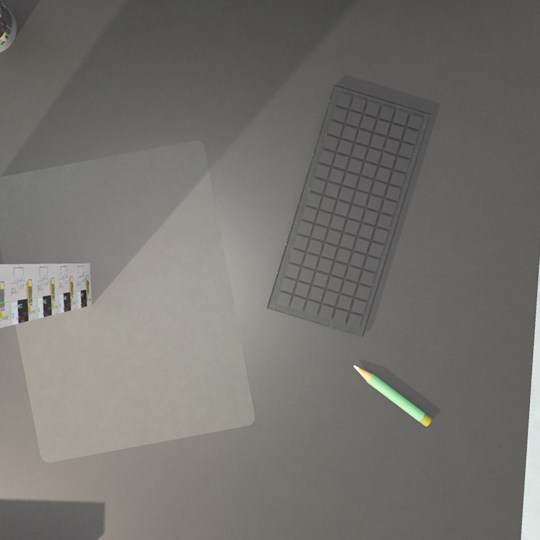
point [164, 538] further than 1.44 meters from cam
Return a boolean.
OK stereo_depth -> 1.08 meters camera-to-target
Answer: False
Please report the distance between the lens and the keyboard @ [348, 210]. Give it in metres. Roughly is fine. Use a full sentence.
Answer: The camera sees the keyboard @ [348, 210] at a depth of 1.05 meters.
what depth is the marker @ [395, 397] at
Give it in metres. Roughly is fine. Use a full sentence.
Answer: The marker @ [395, 397] sits 1.06 meters from the camera.
